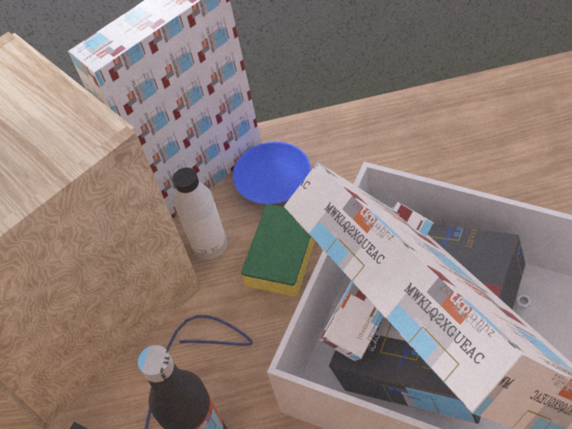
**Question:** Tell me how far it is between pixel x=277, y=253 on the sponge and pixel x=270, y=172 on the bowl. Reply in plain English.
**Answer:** About 0.163 metres apart.

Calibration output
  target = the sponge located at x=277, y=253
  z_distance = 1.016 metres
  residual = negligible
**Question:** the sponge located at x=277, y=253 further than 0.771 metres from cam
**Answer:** Yes.

